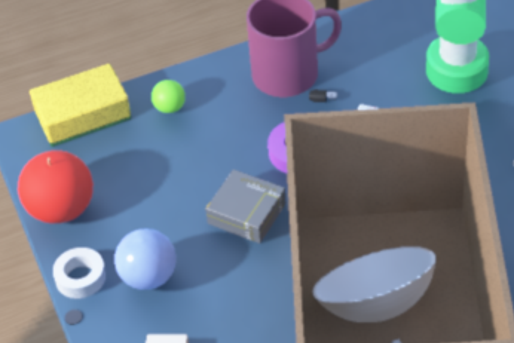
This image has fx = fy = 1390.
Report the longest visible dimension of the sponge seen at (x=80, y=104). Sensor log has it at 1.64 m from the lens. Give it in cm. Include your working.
Distance from the camera ≈ 164.0 cm, as given
Opposite edges: (39, 119), (123, 91)
Span in the image = √((123 - 39)² + (119 - 91)²) = 89 px
True span = distance from the camera × span in the image / focal length = 164.0 × 89 / 1390 = 10.5 cm
